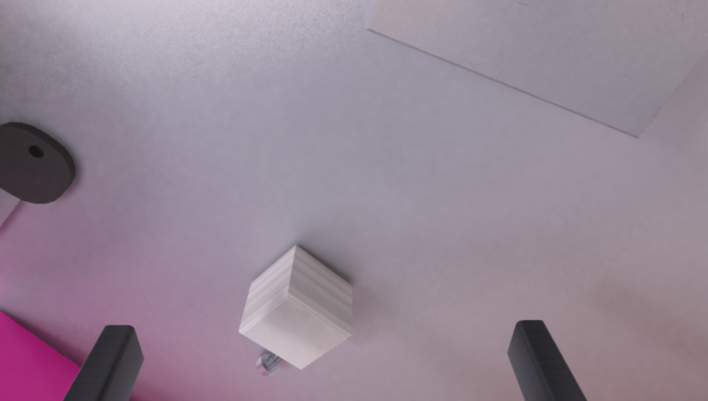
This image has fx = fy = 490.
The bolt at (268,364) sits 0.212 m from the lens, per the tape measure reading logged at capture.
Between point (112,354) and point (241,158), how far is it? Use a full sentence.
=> A straight line from point (241,158) to point (112,354) would be 0.074 m long.
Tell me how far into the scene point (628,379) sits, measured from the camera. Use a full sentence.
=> The depth of point (628,379) is 0.225 m.
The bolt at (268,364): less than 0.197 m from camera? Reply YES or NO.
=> NO
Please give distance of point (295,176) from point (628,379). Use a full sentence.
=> The distance from point (295,176) to point (628,379) is 0.182 m.
